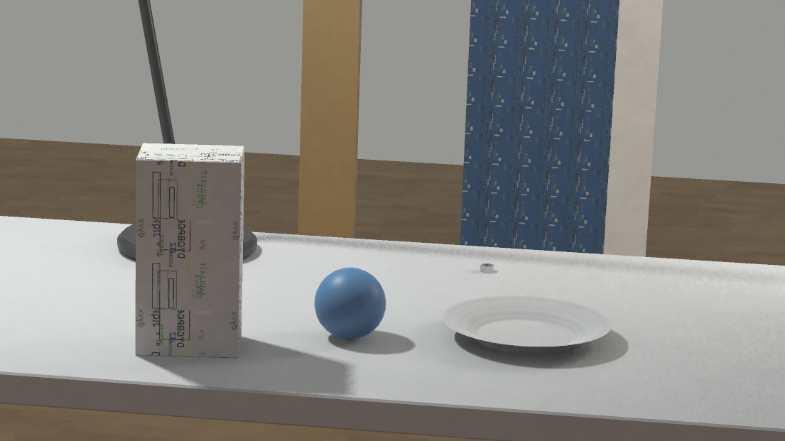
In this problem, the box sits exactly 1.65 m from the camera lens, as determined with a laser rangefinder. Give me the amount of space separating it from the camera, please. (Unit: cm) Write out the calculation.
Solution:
Depth = 165.0 cm (as stated)
Answer: 165.0 cm
